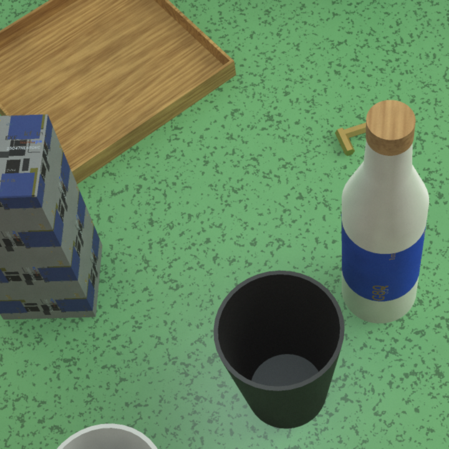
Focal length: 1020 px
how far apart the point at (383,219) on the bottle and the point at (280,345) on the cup 15.7 centimeters.
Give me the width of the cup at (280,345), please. 8.5 centimeters.
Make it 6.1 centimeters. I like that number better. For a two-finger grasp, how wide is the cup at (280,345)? 8.5 centimeters.
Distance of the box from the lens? 69.5 centimeters.
